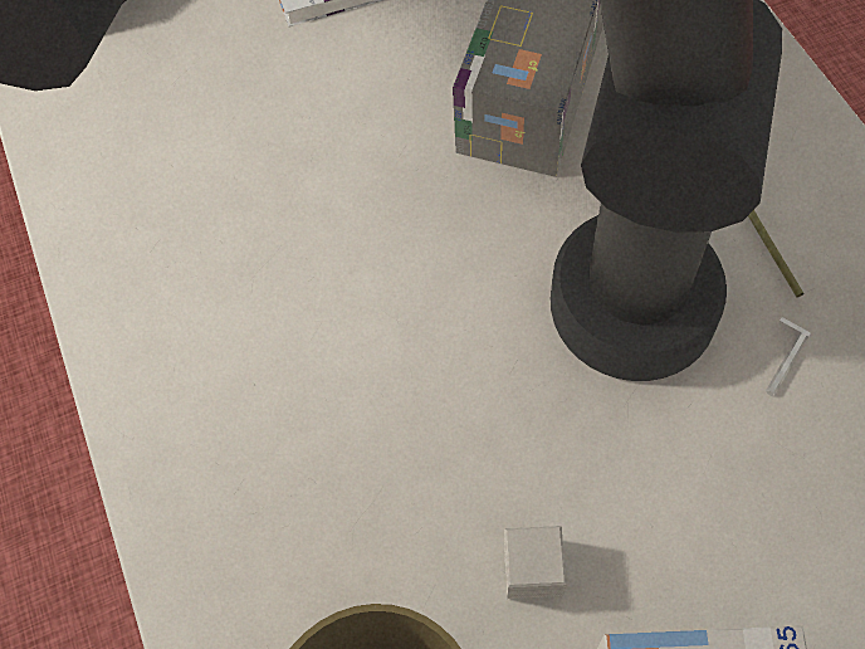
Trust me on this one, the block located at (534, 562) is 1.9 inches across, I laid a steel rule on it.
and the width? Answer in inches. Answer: 1.9
